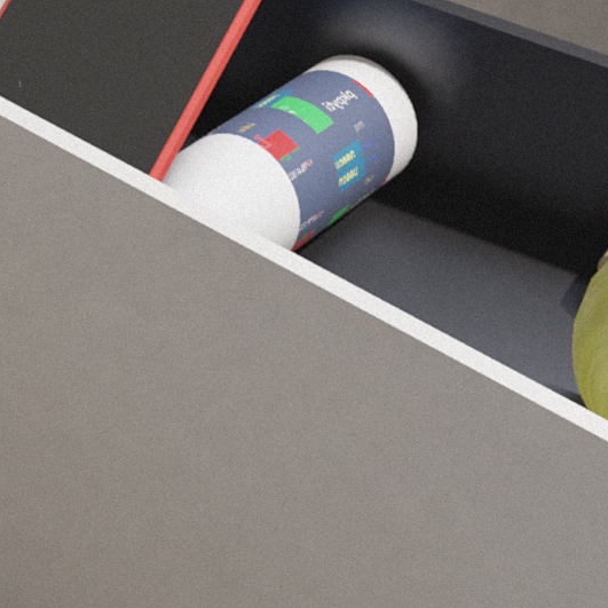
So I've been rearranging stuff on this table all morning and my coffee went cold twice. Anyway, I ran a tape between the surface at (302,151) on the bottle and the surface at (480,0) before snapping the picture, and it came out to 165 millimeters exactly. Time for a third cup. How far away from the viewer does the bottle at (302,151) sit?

That's 734 millimeters.

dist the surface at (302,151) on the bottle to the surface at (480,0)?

Straight line: 165 millimeters.

